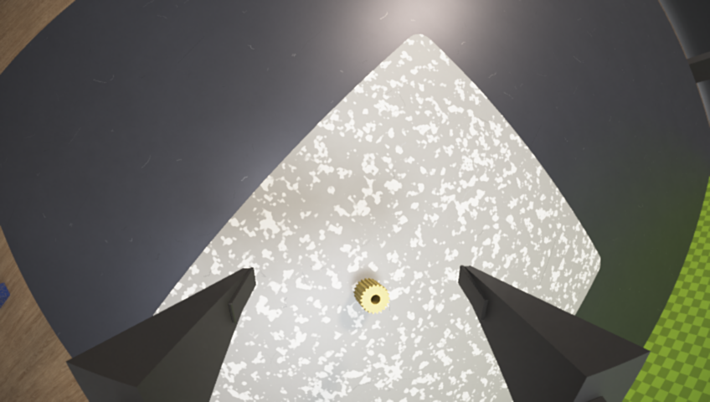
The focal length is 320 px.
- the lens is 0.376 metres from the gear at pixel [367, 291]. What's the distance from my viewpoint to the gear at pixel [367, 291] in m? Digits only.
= 0.376
